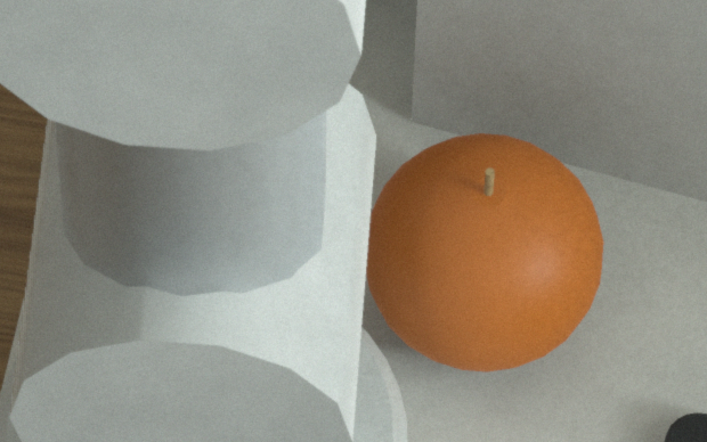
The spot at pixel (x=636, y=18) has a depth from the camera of 124 cm.
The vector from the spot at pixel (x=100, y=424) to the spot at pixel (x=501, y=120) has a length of 22 cm.
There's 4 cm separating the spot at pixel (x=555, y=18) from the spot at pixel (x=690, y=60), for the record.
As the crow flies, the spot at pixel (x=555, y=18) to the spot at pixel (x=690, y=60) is 4 cm.
